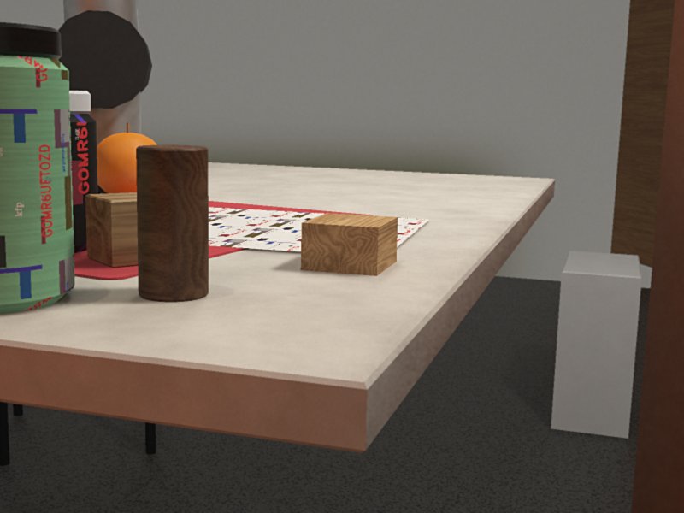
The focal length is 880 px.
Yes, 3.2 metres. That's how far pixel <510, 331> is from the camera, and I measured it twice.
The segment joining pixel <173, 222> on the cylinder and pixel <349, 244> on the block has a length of 0.108 metres.
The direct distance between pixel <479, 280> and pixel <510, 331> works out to 2.76 metres.
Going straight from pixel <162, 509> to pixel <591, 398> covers 1.078 metres.
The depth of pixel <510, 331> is 3.2 metres.
